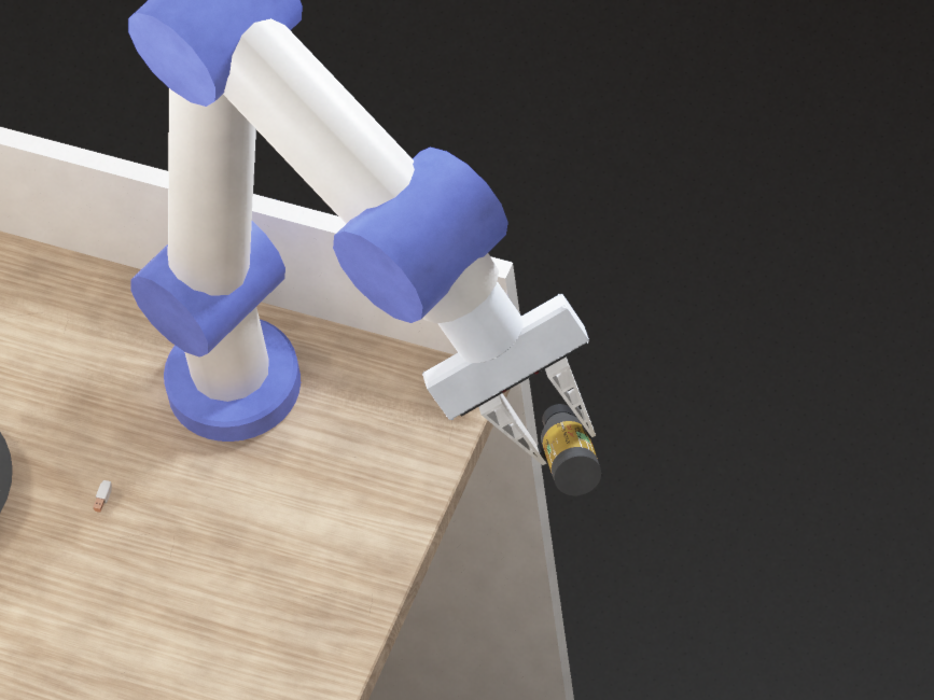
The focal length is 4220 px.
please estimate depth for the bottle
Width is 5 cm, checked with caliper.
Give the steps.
True span ≈ 5.0 cm (as stated)
Opposite edges: (546, 457), (591, 442)
Apparent span = √((591 - 546)² + (457 - 442)²) = 47 px
Distance from the camera = focal length · true span / apparent span = 4220 · 5.0 / 47 = 448.9 cm
